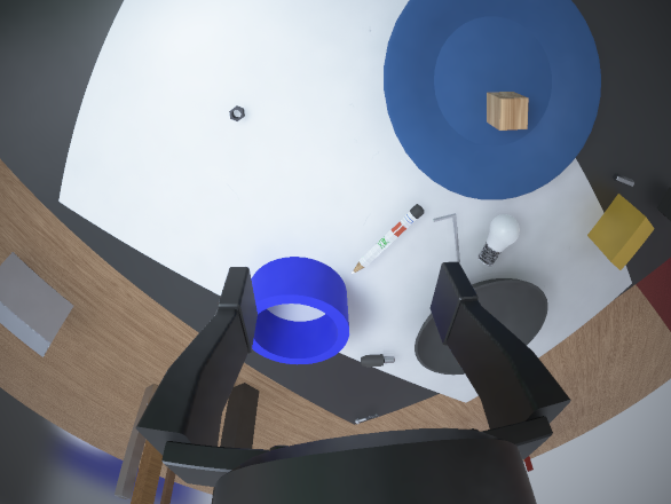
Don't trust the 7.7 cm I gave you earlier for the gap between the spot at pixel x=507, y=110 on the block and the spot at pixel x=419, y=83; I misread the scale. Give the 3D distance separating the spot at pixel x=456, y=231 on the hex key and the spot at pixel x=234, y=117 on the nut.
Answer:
20.2 cm
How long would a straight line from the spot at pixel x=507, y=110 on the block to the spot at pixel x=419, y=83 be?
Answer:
6.2 cm
